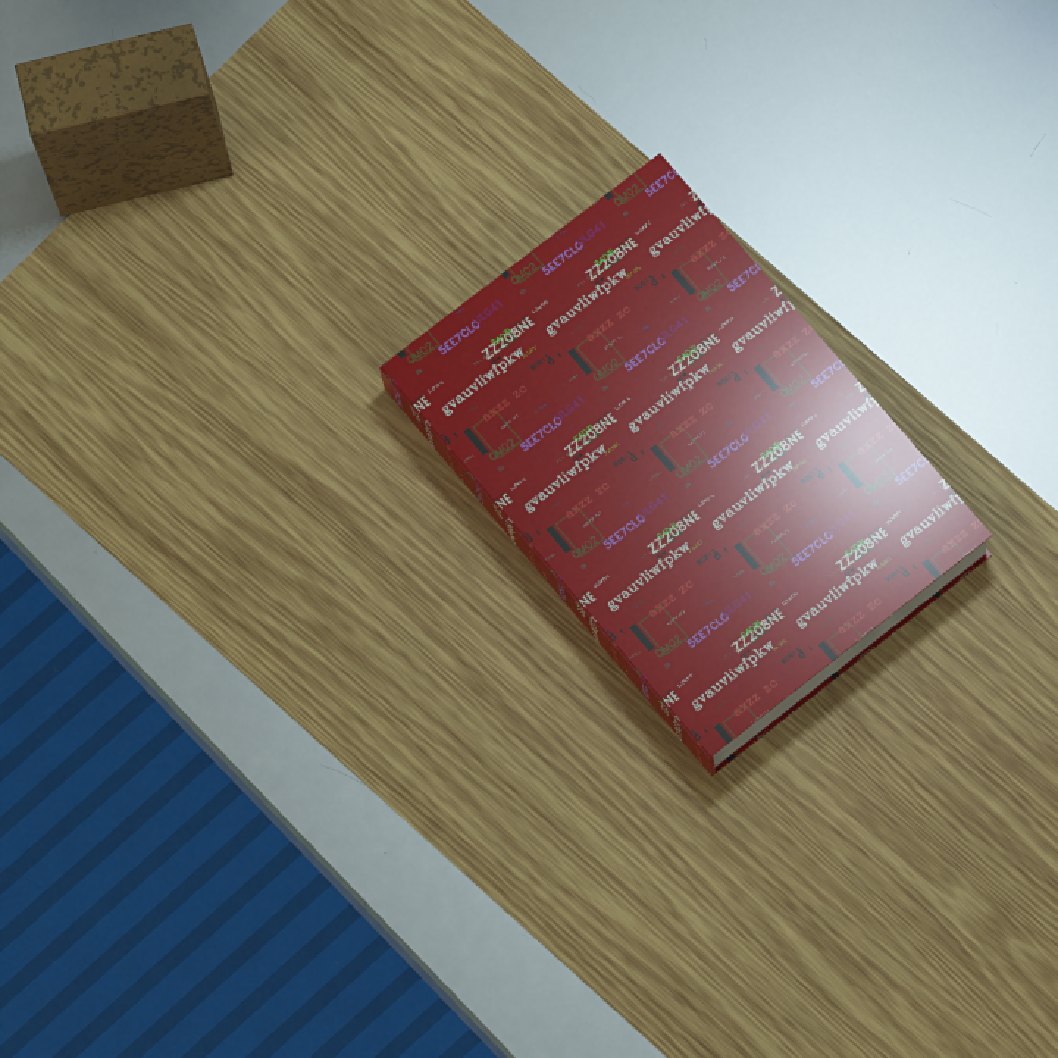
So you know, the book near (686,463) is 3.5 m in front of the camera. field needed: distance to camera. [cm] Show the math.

Depth: about 350.0 cm (given)
Answer: 350.0 cm
